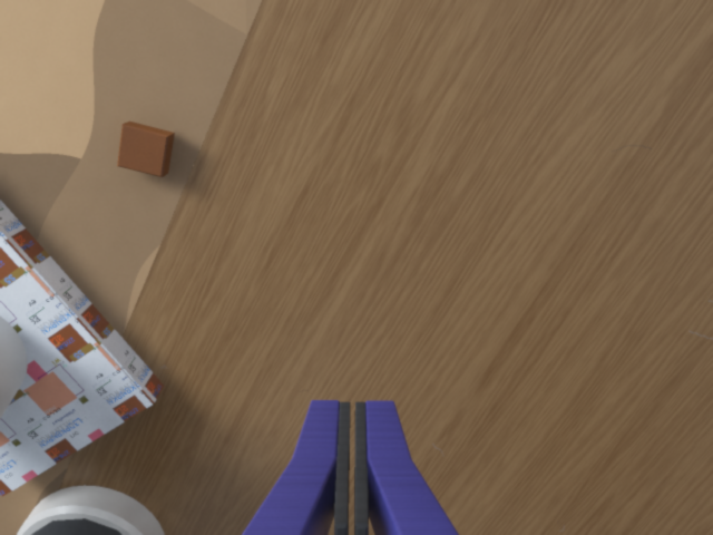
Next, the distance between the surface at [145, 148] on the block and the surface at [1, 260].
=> Around 95 millimetres.
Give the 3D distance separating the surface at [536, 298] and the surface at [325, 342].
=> My estimate is 118 millimetres.
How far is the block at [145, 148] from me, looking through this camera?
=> The camera is 300 millimetres from the block at [145, 148].
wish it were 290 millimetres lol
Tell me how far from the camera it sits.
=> Maybe 300 millimetres.
